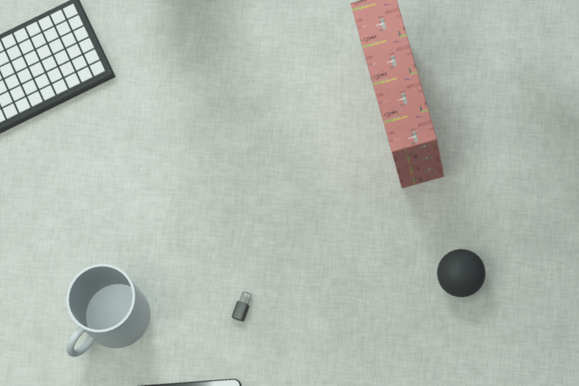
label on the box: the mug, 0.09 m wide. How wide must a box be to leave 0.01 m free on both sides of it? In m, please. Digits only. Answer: 0.11
